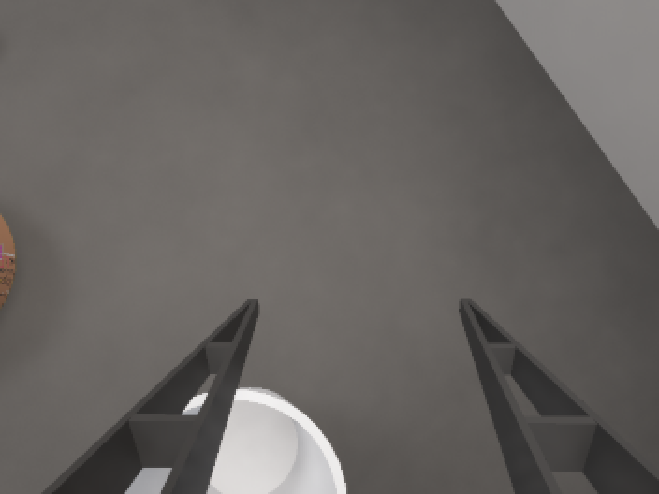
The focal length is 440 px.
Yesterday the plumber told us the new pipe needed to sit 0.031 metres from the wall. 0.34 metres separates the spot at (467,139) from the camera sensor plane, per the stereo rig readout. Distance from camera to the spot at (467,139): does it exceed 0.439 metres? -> no
